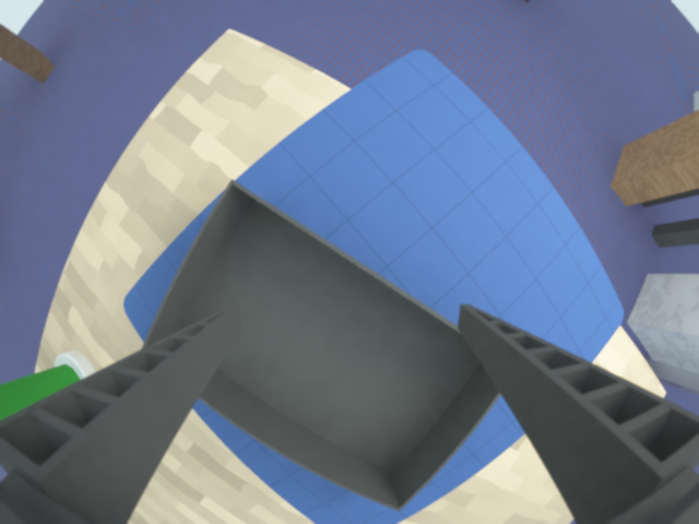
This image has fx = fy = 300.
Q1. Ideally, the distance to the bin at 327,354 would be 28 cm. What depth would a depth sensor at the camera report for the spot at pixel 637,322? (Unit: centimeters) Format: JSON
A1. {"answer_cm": 84.4}

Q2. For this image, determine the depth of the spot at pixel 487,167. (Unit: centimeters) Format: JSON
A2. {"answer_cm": 25.3}

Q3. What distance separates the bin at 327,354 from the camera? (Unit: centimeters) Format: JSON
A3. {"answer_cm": 25}

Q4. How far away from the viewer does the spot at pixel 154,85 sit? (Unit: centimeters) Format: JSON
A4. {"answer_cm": 98.3}

